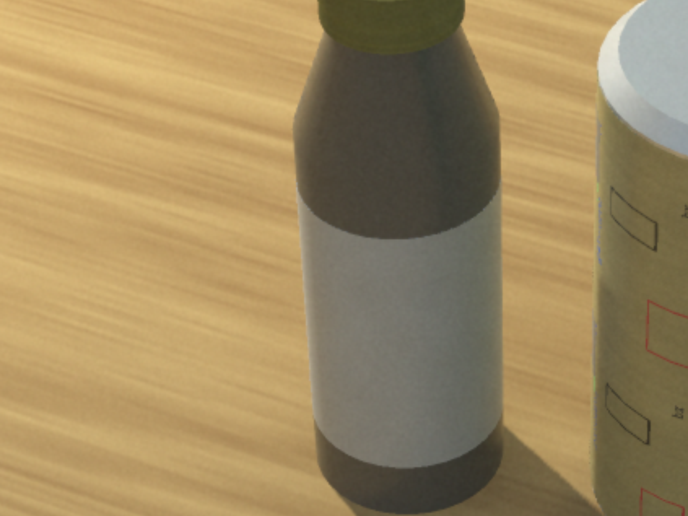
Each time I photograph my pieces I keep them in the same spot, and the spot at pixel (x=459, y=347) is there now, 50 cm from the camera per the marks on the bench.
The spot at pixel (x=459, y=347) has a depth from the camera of 50 cm.
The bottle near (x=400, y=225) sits 48 cm from the camera.
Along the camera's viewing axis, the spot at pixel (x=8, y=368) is 56 cm out.
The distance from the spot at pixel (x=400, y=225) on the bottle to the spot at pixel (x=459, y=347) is 3 cm.
